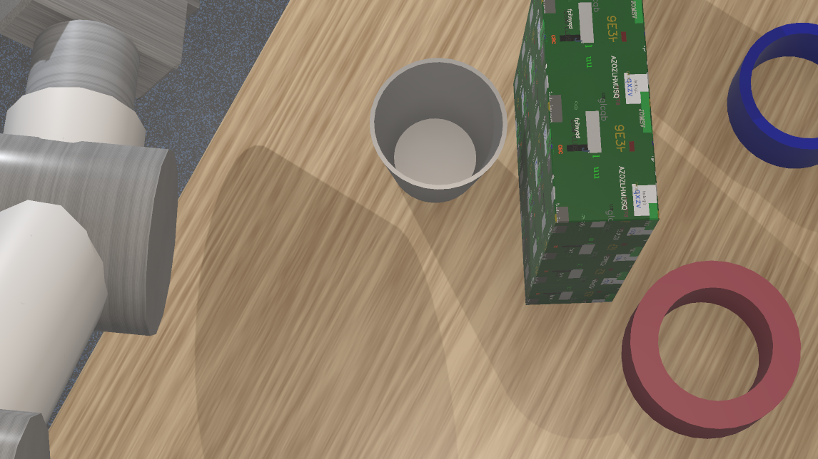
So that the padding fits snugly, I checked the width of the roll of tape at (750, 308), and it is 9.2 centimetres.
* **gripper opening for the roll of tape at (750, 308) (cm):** 9.2
